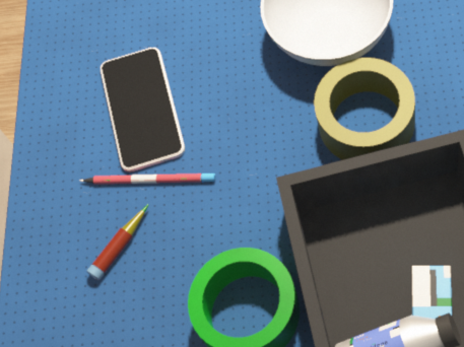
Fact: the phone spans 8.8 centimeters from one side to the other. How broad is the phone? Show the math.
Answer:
True size ≈ 8.8 cm (as stated)
So the width is 8.8 cm.
